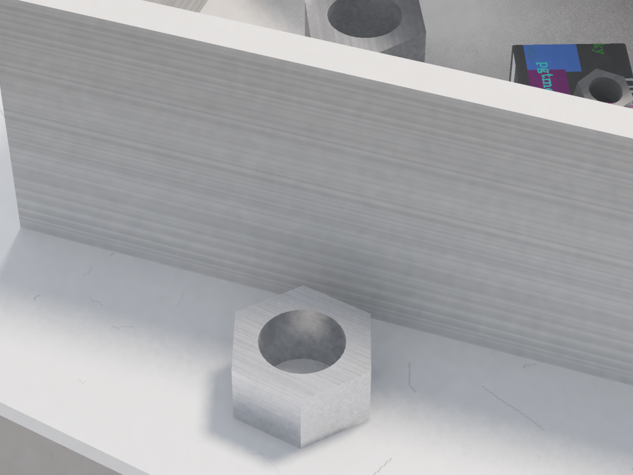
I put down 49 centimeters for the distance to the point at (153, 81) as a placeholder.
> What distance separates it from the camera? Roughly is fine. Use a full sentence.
The point at (153, 81) is at a depth of 44 centimeters.
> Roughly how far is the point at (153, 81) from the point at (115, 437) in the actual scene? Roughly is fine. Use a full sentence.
The Euclidean distance from the point at (153, 81) to the point at (115, 437) measures 8 centimeters.
